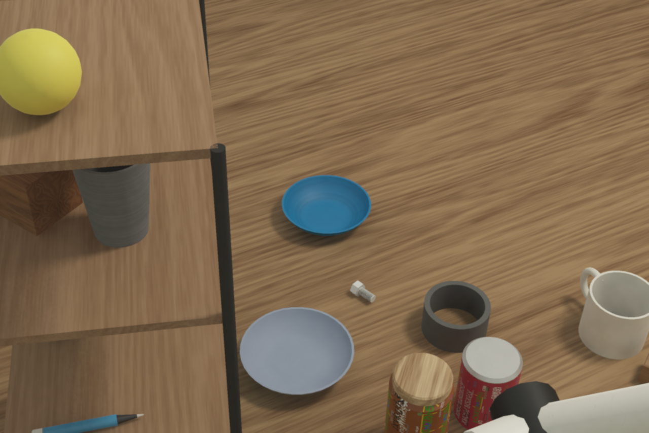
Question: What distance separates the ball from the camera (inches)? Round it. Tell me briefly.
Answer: 30 in or so.

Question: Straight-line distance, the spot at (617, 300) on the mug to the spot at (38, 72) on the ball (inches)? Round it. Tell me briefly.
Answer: Around 37 in.

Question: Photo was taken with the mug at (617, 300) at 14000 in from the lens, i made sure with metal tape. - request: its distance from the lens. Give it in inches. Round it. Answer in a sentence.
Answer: It looks closer to 56 in, so I'd double-check that 14000 in.

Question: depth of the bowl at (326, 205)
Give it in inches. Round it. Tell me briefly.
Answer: Maybe 63 in.

